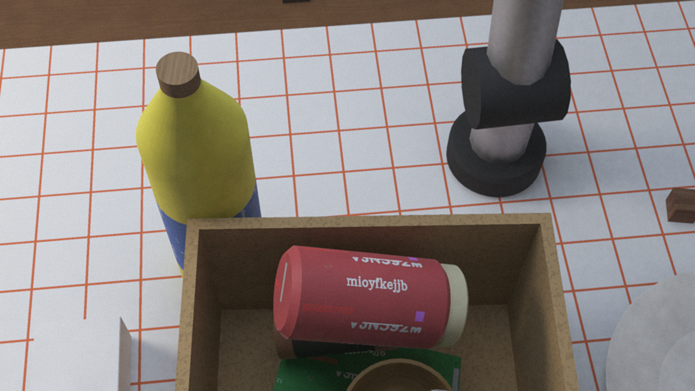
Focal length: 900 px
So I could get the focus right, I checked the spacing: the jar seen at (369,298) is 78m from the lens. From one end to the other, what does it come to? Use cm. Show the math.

78m can't be right, so I'll go by the picture.
Depth ≈ 71.1 cm
Endpoints: (274, 291), (467, 306)
Size in the image = sqrt((467 - 274)^2 + (306 - 291)^2) = 194 px
Actual size = depth * size in the image / focal length = 71.1 * 194 / 900 = 15.3 cm
